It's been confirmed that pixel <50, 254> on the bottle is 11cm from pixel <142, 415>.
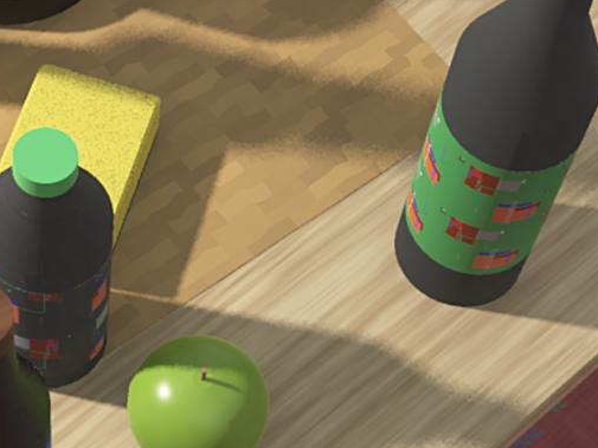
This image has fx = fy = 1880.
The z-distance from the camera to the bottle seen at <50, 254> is 88.3cm.
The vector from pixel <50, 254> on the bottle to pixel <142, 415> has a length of 11cm.
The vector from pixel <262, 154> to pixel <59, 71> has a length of 12.5cm.
